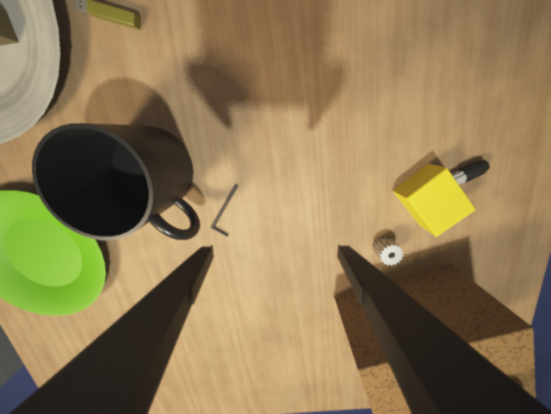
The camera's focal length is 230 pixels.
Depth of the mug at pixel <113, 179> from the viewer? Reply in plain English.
It's about 24.9 cm away.
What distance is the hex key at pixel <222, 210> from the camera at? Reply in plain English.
Depth: 26.5 cm.
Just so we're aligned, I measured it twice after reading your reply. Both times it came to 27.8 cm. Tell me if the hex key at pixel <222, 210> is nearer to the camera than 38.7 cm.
Yes.
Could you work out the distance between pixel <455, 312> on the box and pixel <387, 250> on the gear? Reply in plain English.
Straight line: 8.4 cm.
